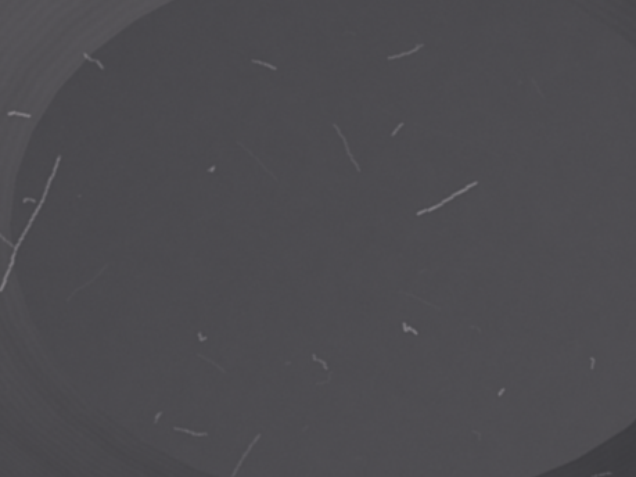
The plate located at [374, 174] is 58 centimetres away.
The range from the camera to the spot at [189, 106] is 58.8 centimetres.
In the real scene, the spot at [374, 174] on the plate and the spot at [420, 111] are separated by 1.4 centimetres, point to point.
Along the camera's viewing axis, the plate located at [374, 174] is 58 centimetres out.
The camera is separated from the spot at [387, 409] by 55.2 centimetres.
